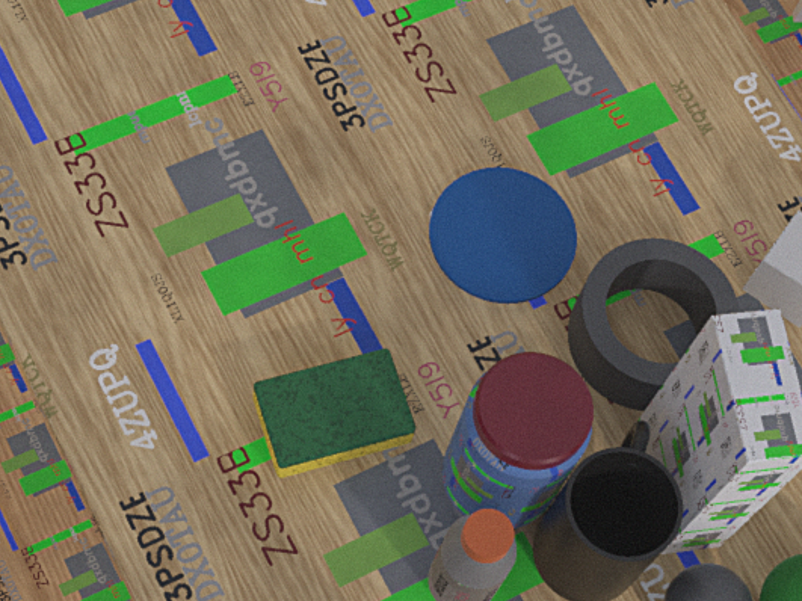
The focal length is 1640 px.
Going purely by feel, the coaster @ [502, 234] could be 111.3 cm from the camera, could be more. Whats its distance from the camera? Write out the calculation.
True size: about 10.4 cm
Opposite edges: (429, 235), (576, 235)
Size in the image = 576 - 429 = 147 px
Distance = focal length * true size / size in the image = 1640 * 10.4 / 147 = 116.0 cm
